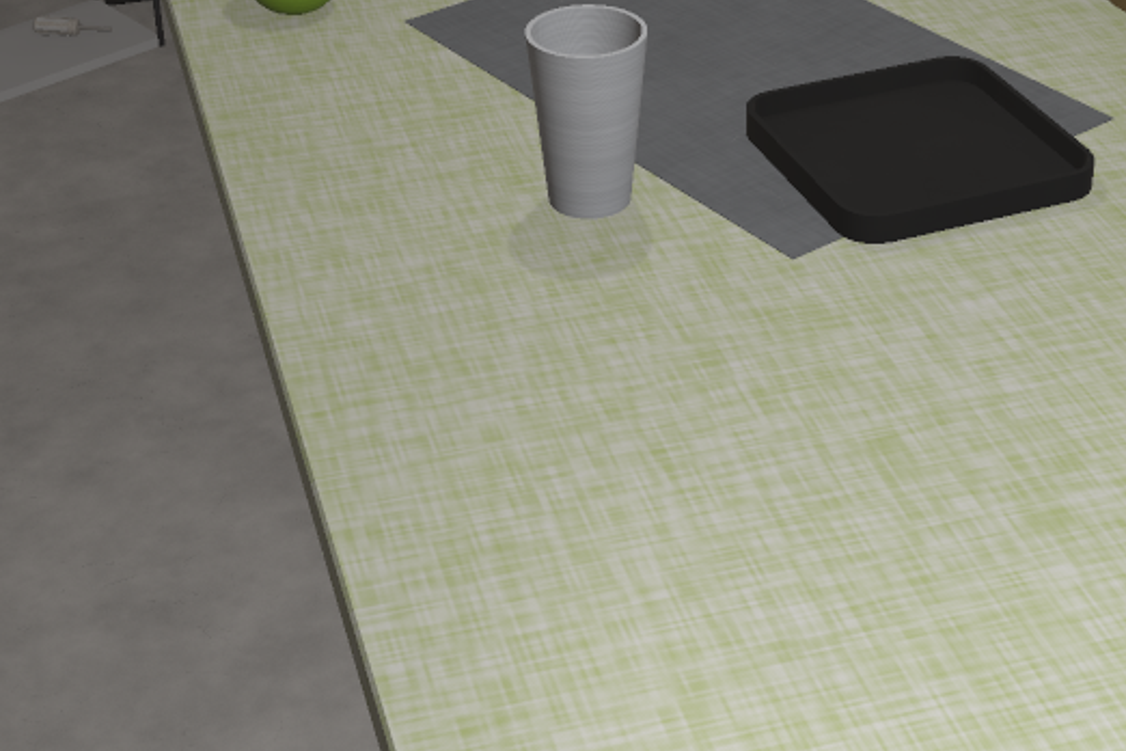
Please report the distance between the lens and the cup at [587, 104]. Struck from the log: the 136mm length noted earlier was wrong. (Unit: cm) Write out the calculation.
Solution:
Actual size: about 11.6 cm
Opposite edges: (585, 5), (585, 216)
Apparent size = 216 - 5 = 211 px
Focal length: about 2210 px
Distance = focal length * actual size / apparent size = 2210 * 11.6 / 211 = 121.5 cm
